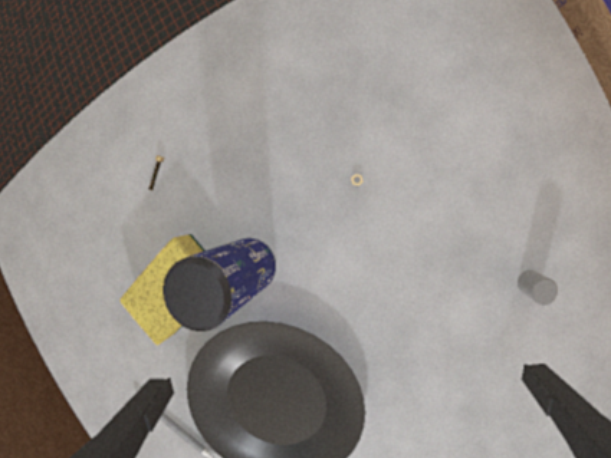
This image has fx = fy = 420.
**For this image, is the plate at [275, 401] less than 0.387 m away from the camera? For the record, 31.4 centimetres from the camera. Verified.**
Yes.

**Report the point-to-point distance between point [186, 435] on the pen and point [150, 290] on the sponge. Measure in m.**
0.139 m.

